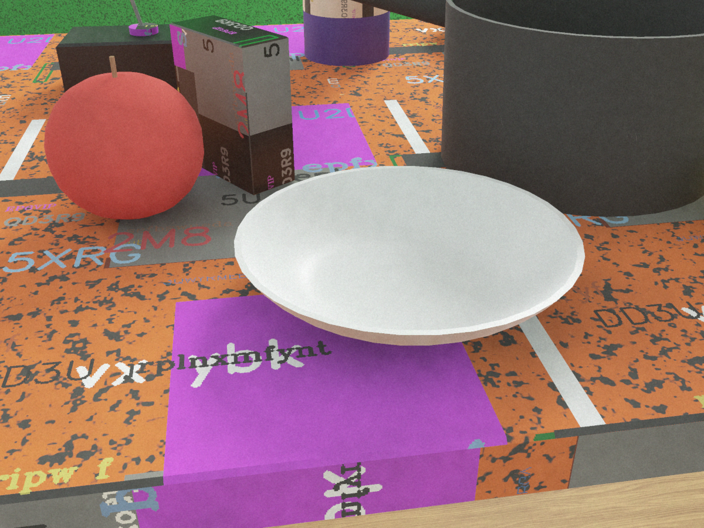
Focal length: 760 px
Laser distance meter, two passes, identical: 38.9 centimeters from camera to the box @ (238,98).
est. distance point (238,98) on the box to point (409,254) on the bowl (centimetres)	12.3
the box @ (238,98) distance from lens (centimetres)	38.9
